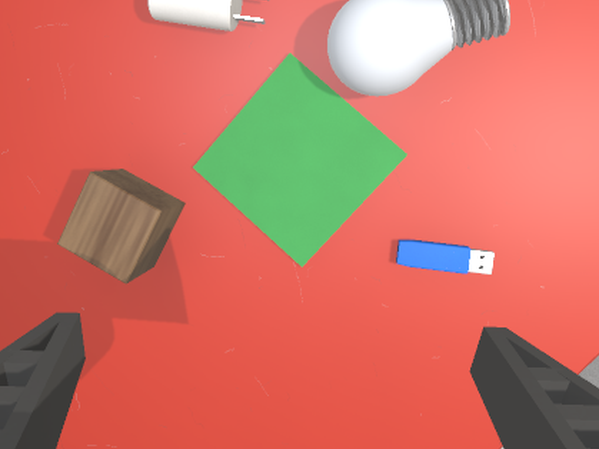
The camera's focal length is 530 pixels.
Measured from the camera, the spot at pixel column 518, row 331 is 30.5 centimetres away.
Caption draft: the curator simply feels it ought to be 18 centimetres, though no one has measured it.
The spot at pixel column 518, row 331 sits 30.5 centimetres from the camera.
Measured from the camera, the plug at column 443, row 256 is 29.5 centimetres away.
